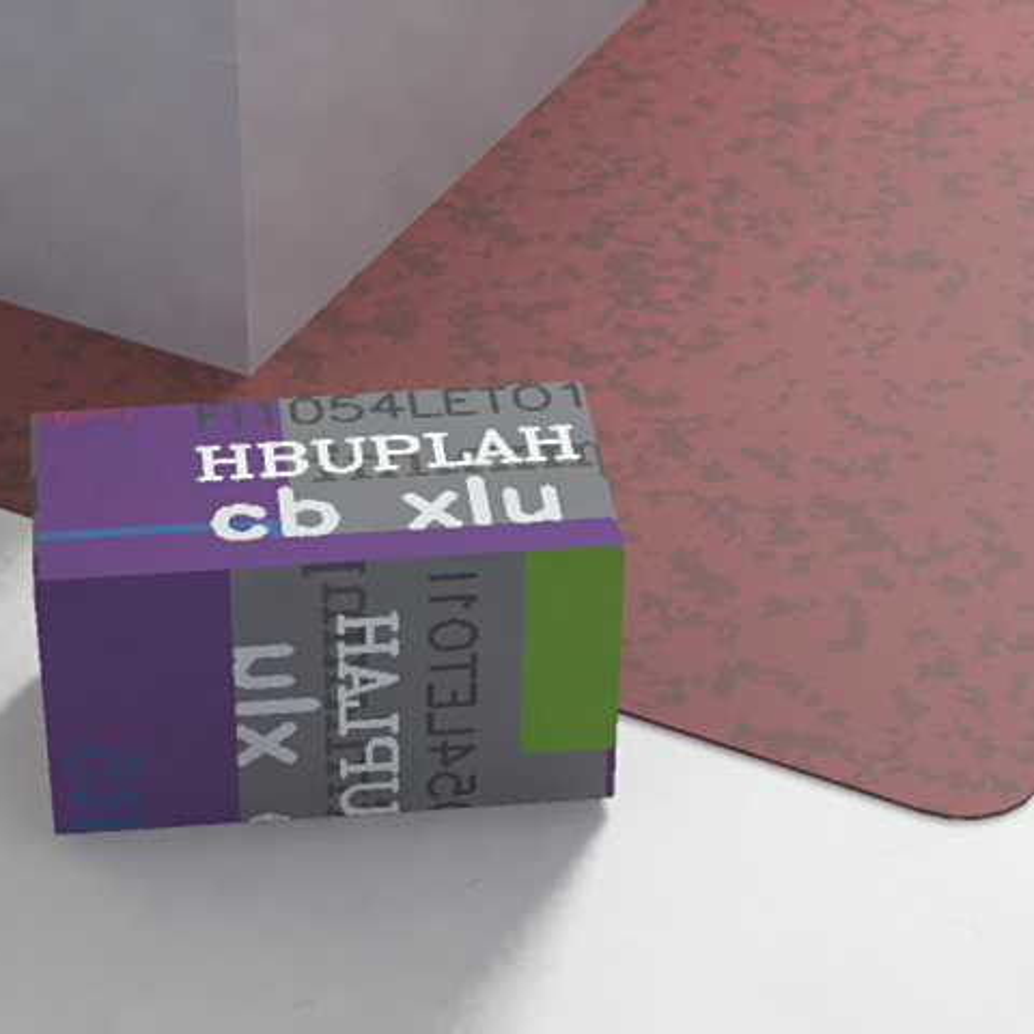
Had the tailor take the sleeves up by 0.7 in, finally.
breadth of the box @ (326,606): 3.1 in
